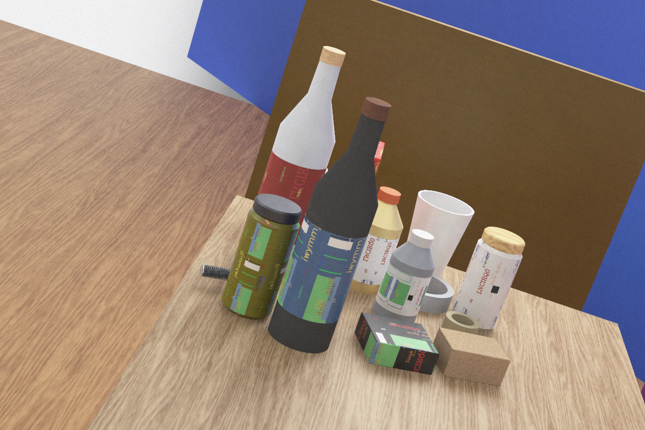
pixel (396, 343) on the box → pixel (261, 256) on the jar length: 0.19 metres
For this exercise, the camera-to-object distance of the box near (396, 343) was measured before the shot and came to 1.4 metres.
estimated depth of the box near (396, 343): 1.4 metres
